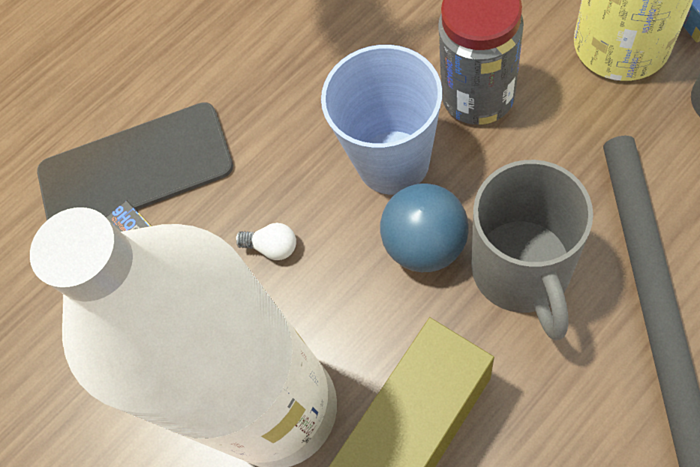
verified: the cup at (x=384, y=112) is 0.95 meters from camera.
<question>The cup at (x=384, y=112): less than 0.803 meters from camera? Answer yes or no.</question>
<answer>no</answer>
